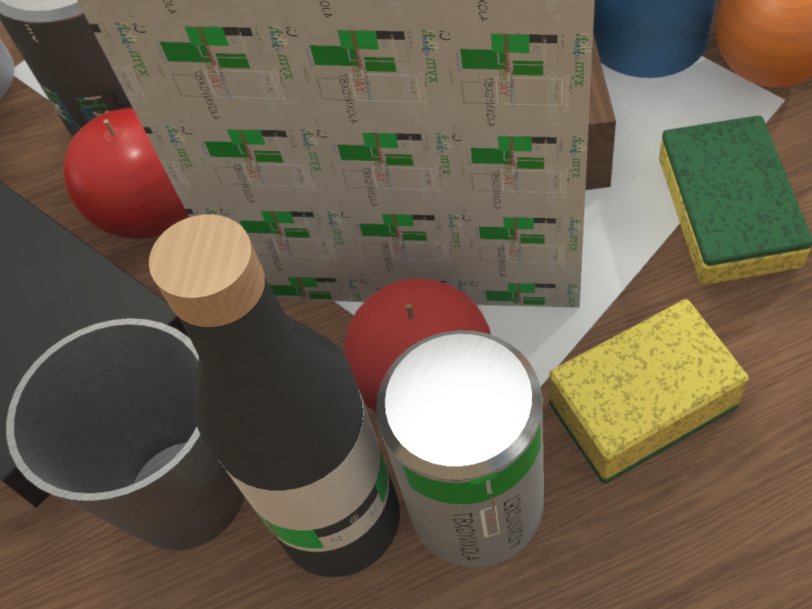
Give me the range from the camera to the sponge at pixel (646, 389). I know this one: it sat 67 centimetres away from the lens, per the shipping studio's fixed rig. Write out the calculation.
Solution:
Depth ≈ 67.0 cm (from the question)
There's nothing to calculate: the depth is 67.0 cm.
